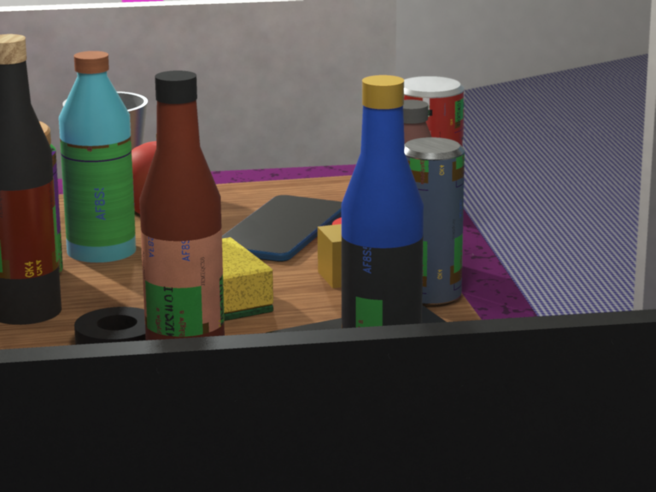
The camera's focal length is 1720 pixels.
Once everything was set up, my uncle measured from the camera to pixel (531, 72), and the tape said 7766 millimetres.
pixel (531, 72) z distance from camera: 7766 millimetres
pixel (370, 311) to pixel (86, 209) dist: 511 millimetres
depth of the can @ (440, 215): 1922 millimetres
